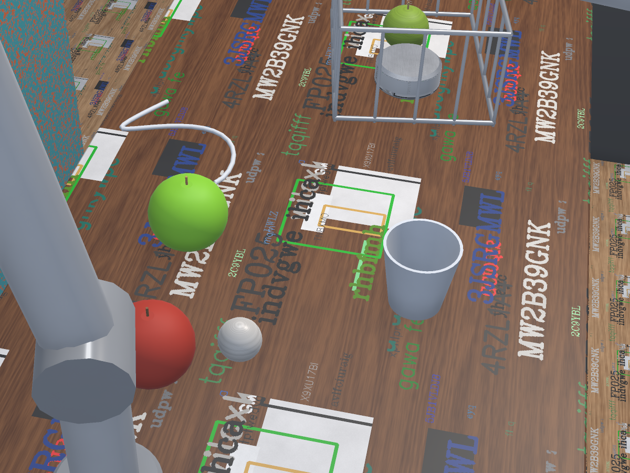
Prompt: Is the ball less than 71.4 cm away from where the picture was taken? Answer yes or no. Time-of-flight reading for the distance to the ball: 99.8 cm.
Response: no

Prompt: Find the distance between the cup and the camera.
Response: approximately 109.3 cm

